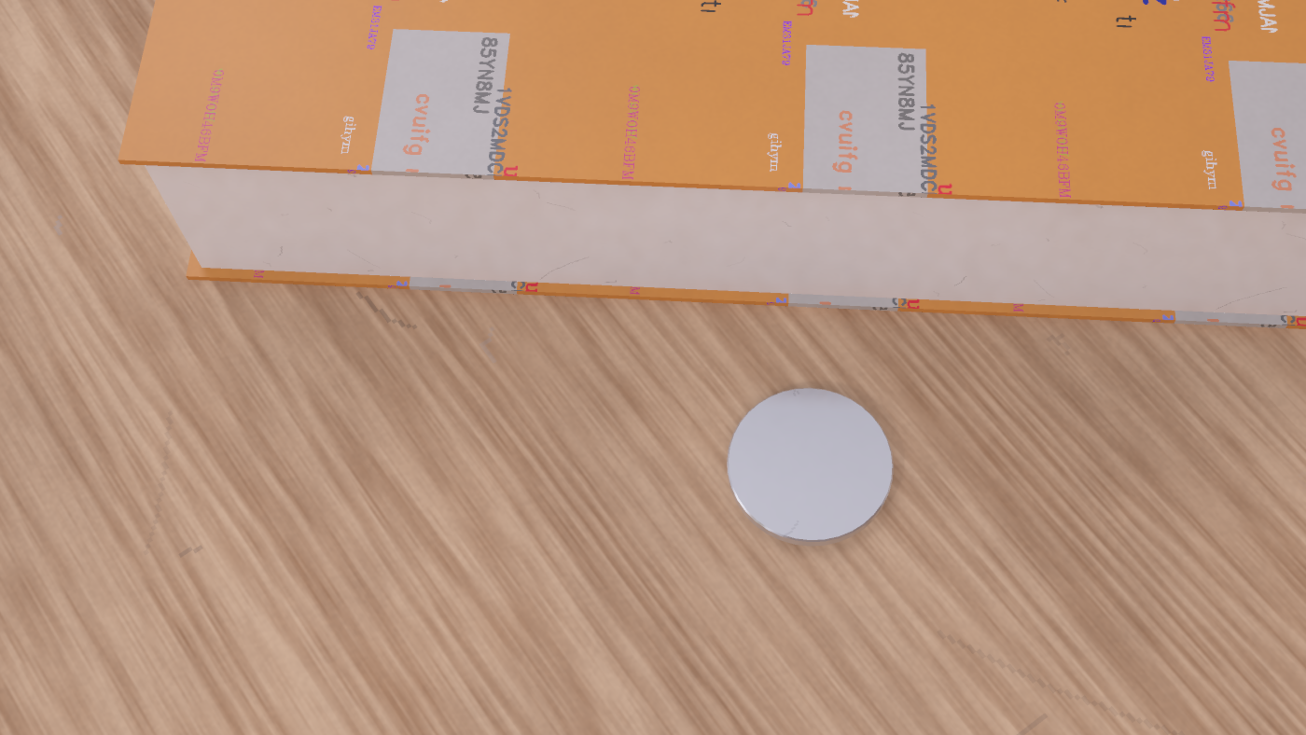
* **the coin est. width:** 0.9 in.
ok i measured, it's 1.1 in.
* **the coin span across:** 1.1 in.
